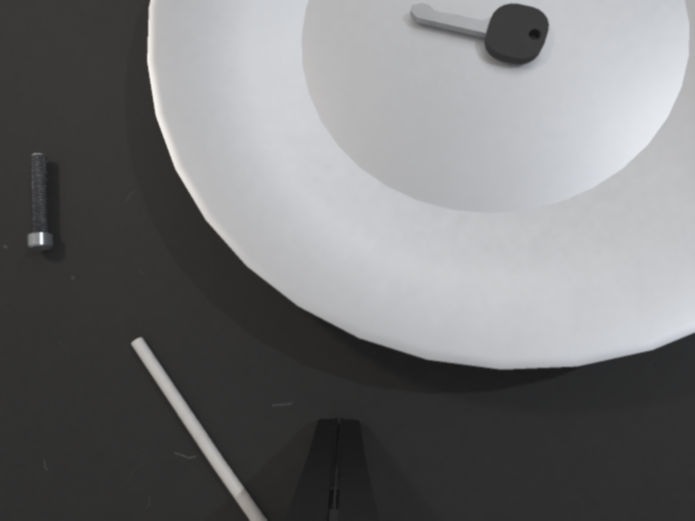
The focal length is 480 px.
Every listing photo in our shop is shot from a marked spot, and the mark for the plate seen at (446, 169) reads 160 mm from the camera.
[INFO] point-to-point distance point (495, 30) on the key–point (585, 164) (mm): 54
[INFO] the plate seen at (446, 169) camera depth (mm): 160
